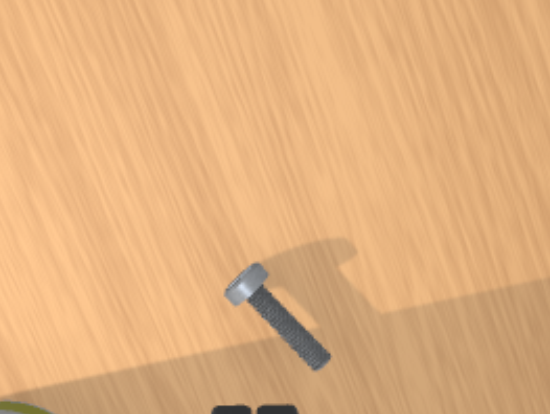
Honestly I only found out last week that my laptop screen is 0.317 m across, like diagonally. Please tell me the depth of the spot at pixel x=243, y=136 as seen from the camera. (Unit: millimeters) 177
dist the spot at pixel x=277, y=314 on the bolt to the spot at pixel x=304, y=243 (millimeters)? 25
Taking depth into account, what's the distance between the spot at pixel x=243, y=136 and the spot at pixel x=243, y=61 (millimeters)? 23
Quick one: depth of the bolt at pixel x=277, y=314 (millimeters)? 172
